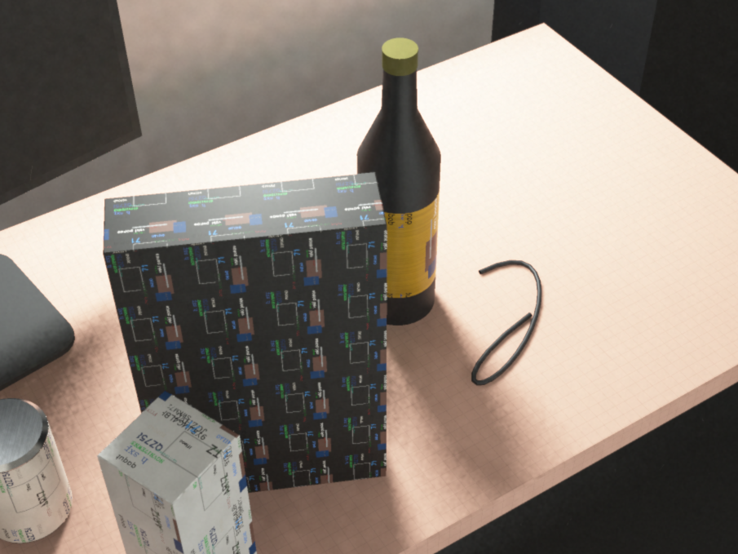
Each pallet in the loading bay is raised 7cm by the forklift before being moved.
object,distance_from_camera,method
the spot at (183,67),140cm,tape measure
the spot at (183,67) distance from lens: 140cm
